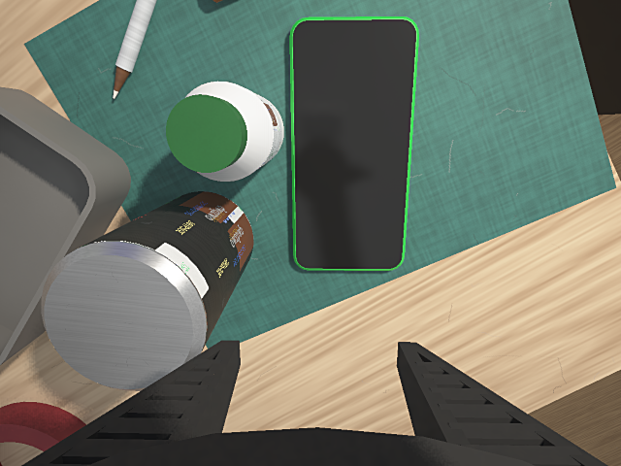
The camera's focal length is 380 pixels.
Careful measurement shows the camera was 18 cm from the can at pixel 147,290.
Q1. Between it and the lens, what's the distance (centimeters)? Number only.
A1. 18

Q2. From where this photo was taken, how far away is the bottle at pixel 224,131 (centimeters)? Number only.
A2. 18.7

